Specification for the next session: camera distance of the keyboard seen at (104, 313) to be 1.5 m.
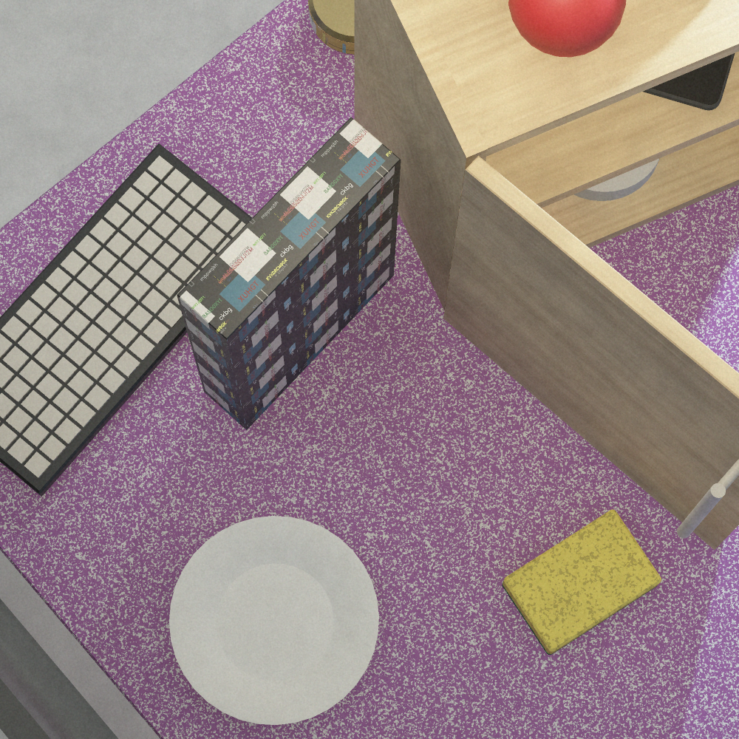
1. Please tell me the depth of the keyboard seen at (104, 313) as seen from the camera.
about 1.8 m
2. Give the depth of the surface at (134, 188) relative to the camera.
about 1.8 m
